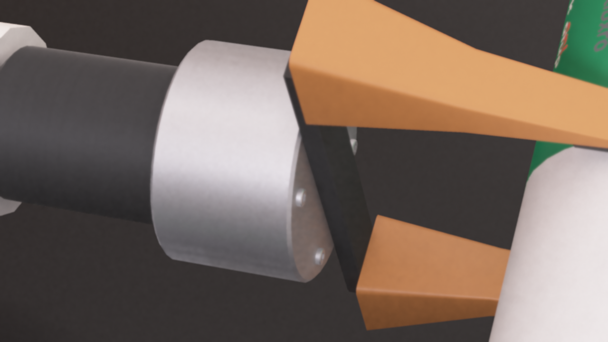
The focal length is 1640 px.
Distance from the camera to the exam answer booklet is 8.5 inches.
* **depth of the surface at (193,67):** 17.9 inches
